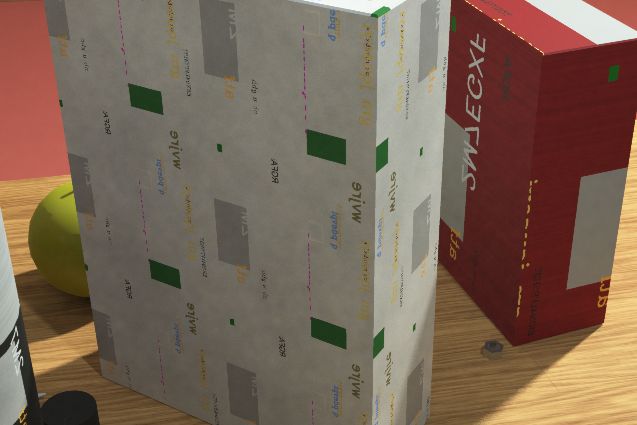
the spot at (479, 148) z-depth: 0.55 metres.
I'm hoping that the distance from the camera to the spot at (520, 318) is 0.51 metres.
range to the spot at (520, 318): 0.55 metres.
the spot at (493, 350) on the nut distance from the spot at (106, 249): 0.21 metres.
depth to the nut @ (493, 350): 0.55 metres.
